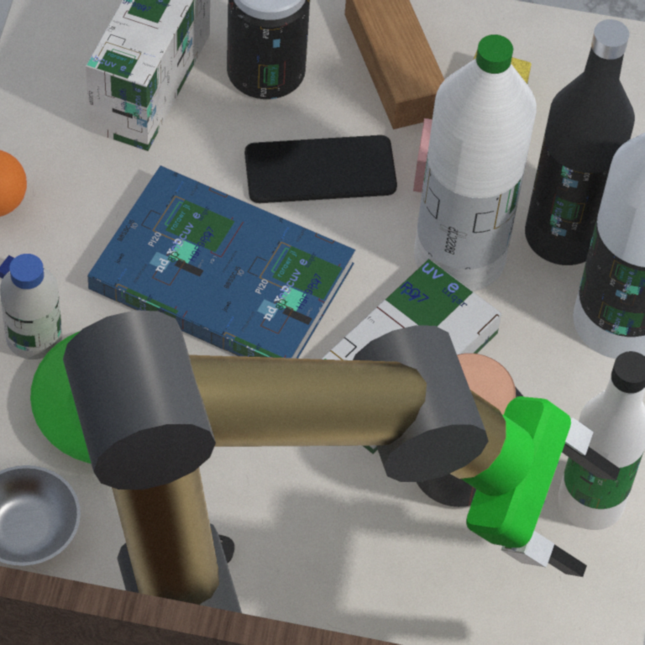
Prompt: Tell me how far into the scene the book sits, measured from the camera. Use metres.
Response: It's about 2.19 m away.

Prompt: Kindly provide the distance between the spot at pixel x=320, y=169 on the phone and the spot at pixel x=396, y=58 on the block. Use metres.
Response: I get 0.14 m.

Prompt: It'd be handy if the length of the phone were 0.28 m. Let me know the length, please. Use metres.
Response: 0.14 m or so.

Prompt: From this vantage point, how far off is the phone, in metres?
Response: Its depth is about 2.27 m.

